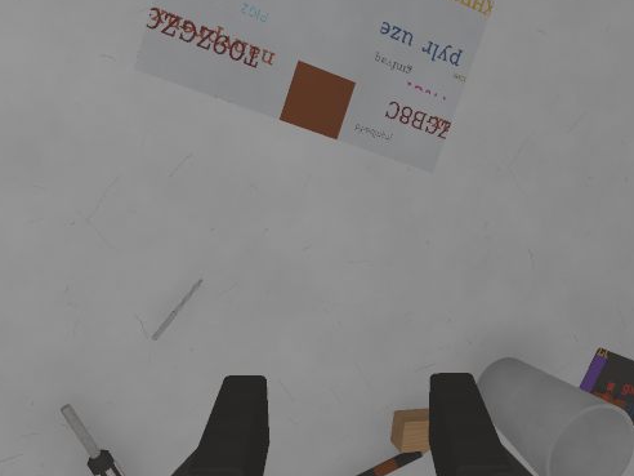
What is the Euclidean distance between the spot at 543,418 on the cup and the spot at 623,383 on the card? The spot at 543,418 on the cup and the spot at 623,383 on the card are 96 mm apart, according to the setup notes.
96 mm

